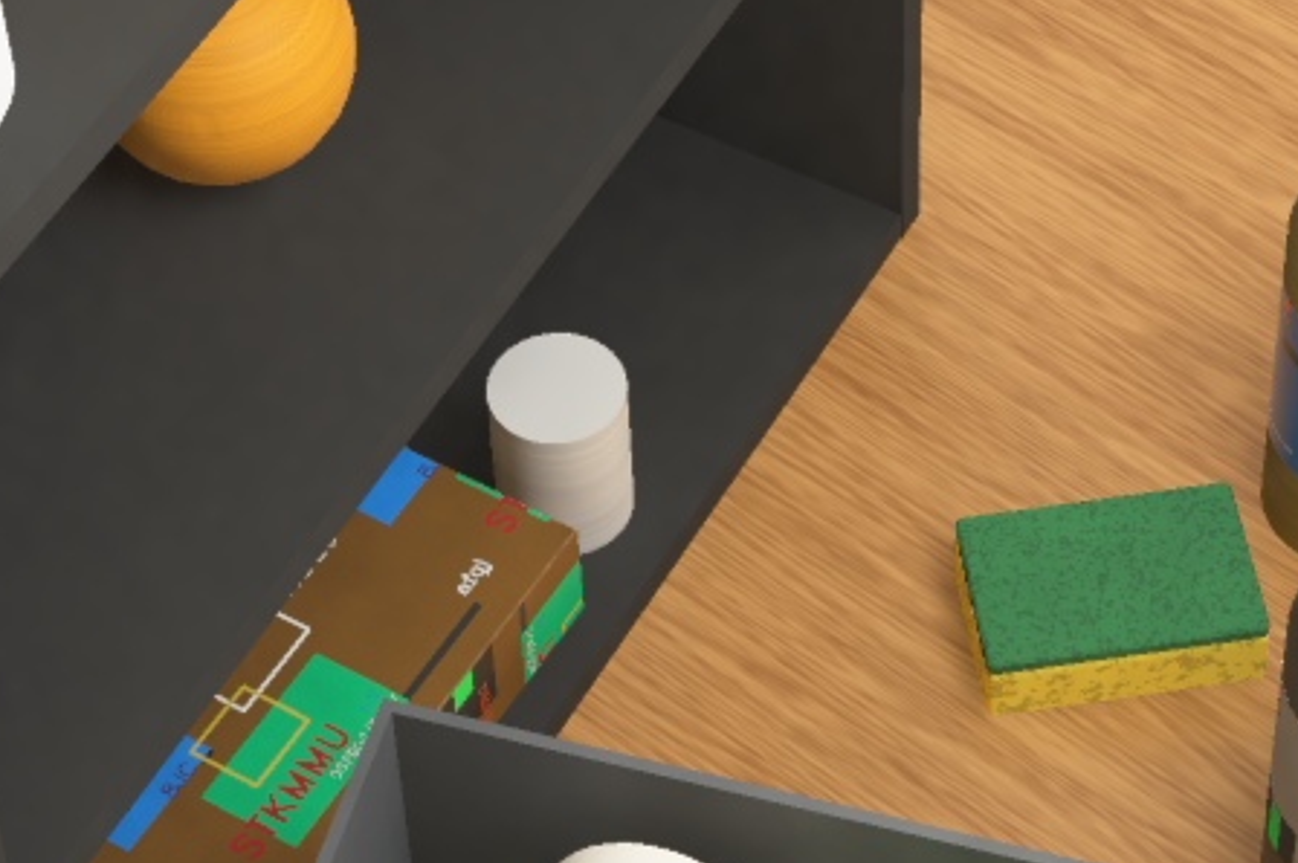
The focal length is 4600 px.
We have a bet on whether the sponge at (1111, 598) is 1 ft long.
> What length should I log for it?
0.3 ft
